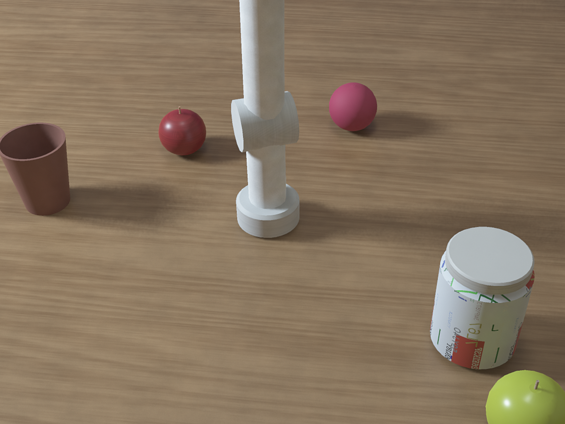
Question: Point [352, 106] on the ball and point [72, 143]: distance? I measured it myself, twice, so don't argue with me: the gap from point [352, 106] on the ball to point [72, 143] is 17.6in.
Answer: It's 17.6in, as stated.

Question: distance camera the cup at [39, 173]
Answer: The camera is 40.8in from the cup at [39, 173].

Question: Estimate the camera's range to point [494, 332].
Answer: 32.4in.

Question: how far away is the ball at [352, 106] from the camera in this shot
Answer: The depth is 46.8in.

